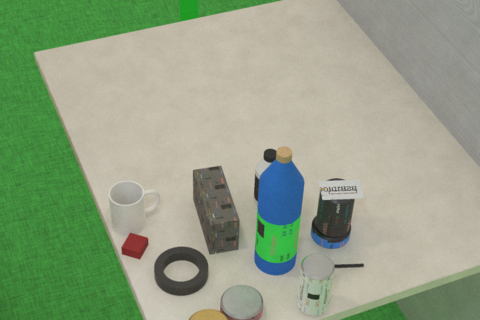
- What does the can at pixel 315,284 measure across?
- 0.06 m.
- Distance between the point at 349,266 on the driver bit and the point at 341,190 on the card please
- 0.17 m.
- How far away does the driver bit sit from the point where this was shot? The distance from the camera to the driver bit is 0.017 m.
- That 0.017 m doesn't fit this picture. I'd estimate 1.88 m.
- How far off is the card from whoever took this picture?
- 1.84 m.
